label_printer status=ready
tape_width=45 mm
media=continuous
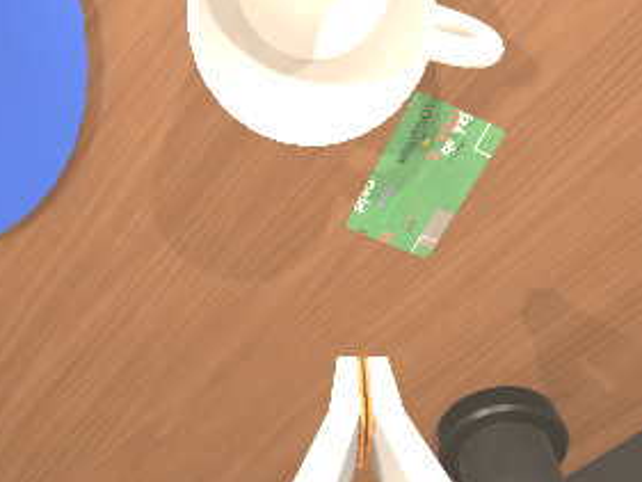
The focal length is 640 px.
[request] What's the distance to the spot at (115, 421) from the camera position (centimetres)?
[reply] The camera sees the spot at (115, 421) at a depth of 44.5 centimeters.
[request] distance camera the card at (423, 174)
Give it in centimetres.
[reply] The distance from the camera to the card at (423, 174) is 35.4 centimeters.
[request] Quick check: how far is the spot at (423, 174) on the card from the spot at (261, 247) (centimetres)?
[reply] The segment joining the spot at (423, 174) on the card and the spot at (261, 247) has a length of 10.3 centimeters.
